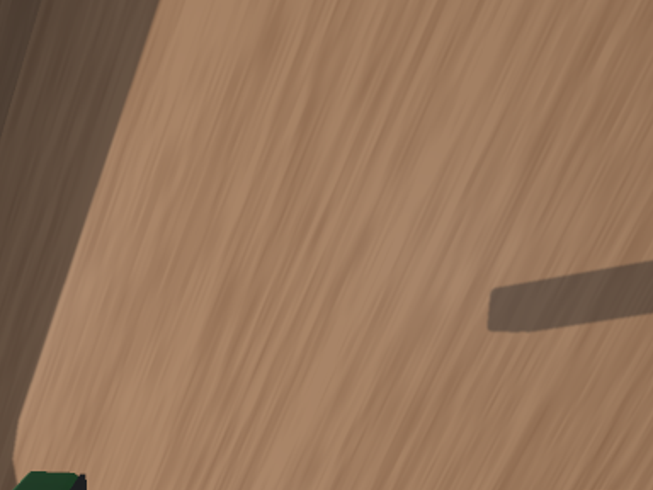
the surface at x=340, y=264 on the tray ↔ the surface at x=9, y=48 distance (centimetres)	9.7
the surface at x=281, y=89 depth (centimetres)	13
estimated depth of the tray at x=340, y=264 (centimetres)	13.8
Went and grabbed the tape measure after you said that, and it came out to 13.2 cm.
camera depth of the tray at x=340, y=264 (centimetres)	13.2
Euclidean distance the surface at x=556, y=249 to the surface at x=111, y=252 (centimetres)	11.1
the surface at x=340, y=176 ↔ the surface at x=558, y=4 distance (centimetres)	6.1
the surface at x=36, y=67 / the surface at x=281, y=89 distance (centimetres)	6
